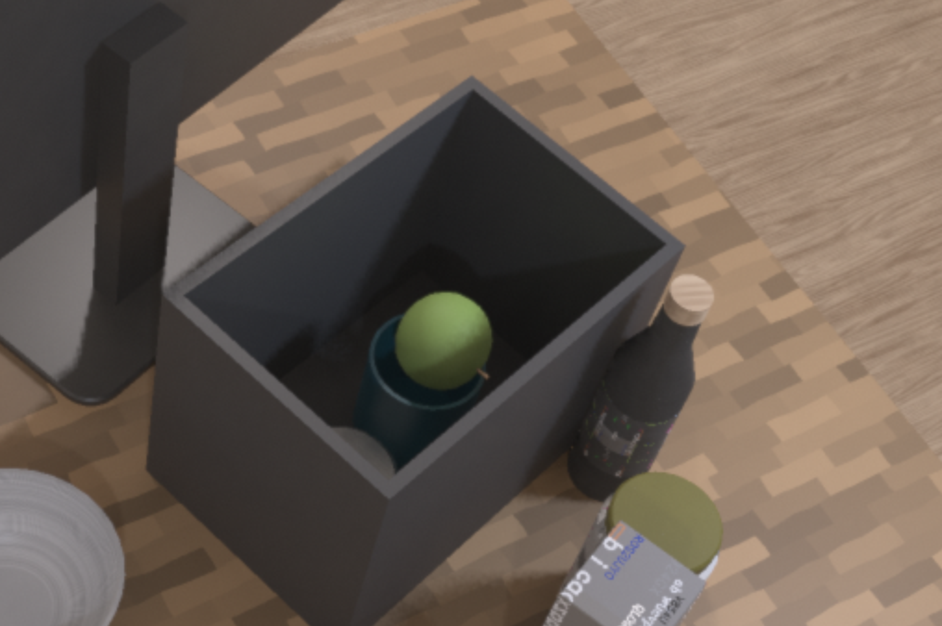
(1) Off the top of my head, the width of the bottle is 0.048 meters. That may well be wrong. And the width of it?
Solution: 0.058 meters
